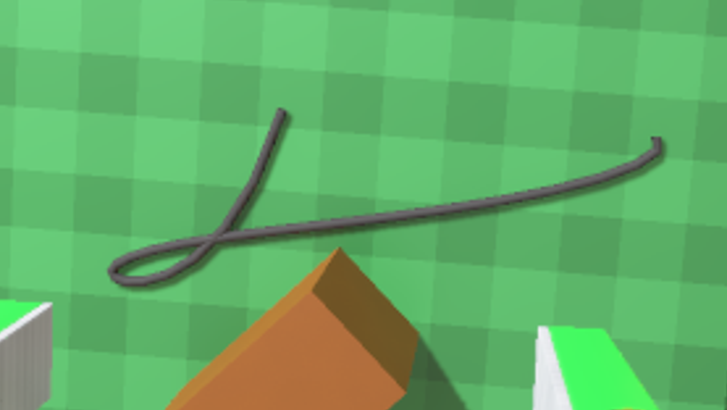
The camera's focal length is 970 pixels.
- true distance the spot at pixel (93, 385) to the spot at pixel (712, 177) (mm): 274
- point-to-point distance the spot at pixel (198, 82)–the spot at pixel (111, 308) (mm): 103
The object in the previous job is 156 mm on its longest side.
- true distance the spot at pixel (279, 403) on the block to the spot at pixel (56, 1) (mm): 187
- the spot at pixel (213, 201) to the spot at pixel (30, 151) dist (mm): 79
